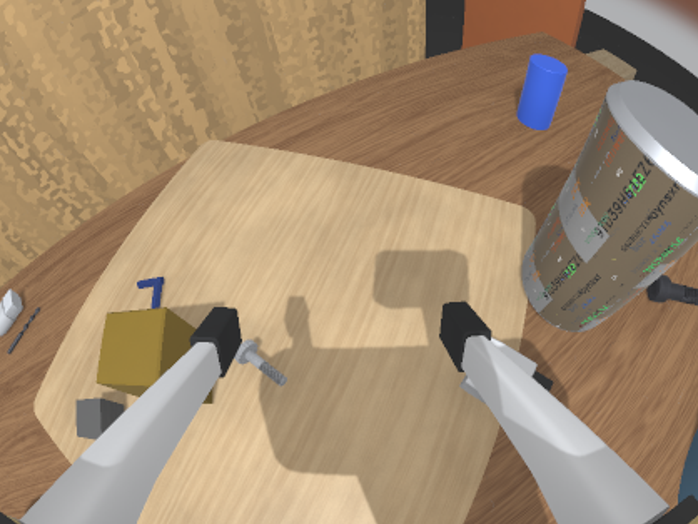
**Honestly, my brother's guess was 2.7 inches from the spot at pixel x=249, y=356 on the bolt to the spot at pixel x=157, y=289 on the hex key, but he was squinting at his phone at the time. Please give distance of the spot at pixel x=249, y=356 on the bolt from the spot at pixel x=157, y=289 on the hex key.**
3.4 inches

